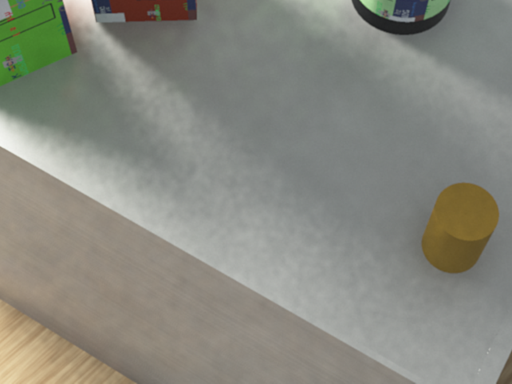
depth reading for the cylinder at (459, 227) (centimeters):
51.4
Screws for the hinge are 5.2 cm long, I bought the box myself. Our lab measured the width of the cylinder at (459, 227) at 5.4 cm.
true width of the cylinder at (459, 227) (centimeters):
5.4
